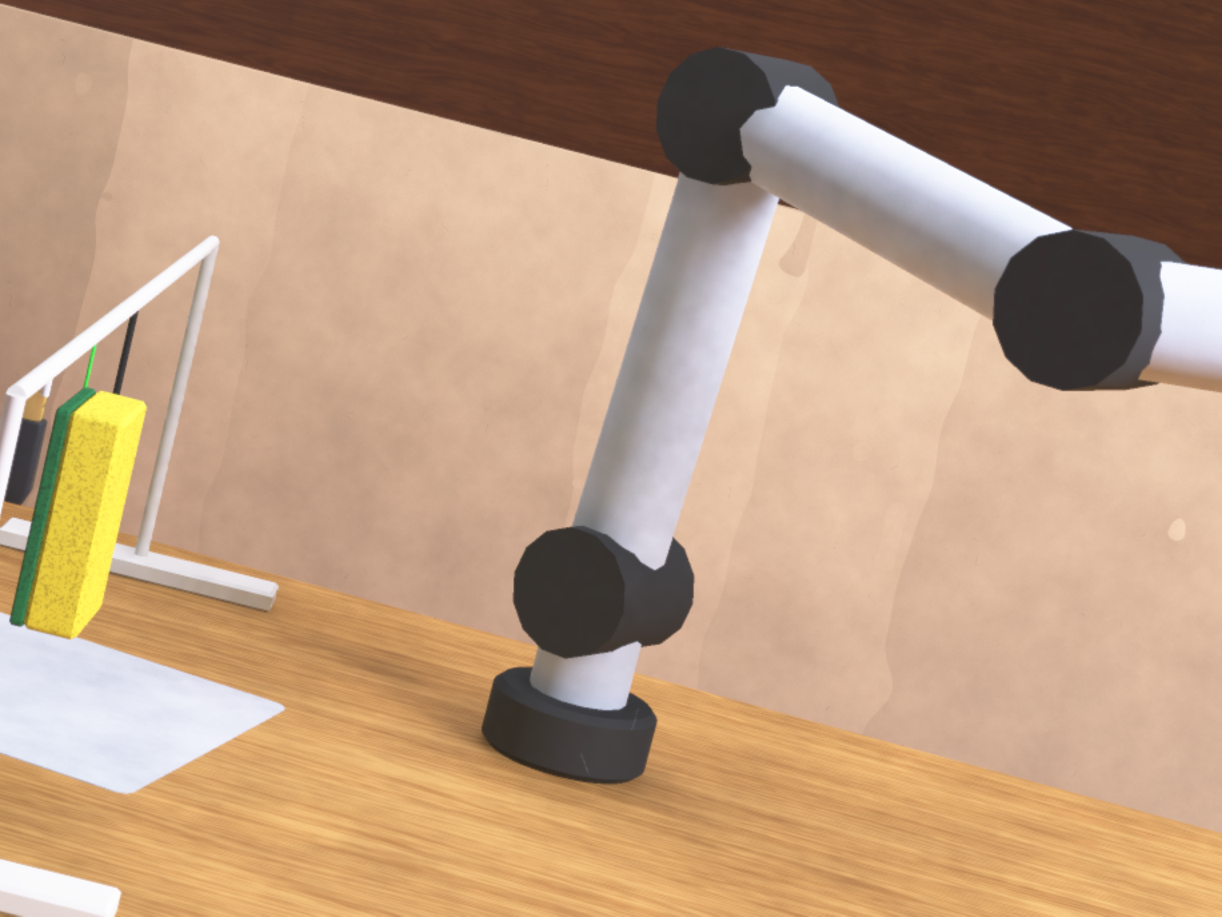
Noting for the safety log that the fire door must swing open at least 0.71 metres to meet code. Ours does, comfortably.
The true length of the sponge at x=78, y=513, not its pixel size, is 0.11 metres.
